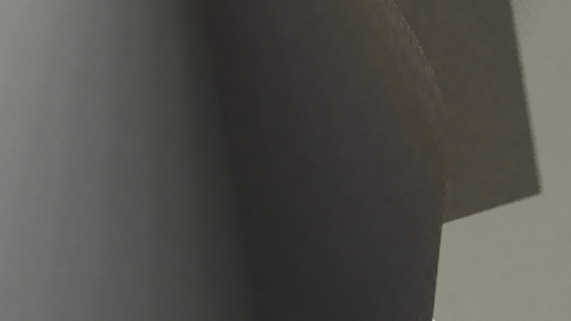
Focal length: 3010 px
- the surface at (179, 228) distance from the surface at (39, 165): 17 mm
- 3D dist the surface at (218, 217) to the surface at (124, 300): 14 mm
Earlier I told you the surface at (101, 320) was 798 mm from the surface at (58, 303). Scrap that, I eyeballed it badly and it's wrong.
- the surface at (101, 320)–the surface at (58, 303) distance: 5 mm
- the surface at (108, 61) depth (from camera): 319 mm
